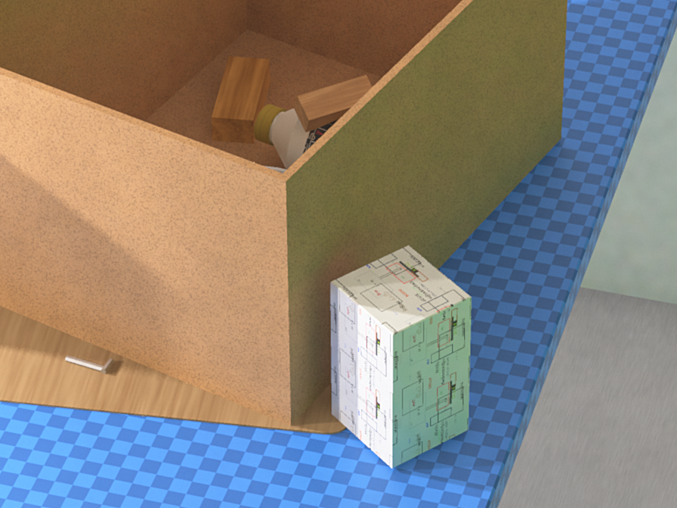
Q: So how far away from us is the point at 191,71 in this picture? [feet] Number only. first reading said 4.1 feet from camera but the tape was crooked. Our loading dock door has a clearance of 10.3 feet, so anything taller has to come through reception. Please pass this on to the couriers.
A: 8.7
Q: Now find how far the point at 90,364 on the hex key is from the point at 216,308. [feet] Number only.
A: 0.4
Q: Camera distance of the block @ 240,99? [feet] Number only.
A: 8.5
